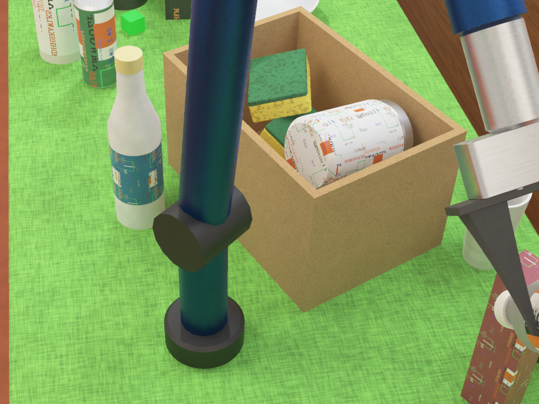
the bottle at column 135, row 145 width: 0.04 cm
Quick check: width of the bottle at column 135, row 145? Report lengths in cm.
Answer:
About 5.8 cm, going by the photo. Is 0.04 cm a typo?
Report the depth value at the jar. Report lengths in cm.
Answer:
Approximately 96.7 cm.
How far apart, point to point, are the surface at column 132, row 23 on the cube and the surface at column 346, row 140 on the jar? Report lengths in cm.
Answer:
I'd say 55.8 cm.
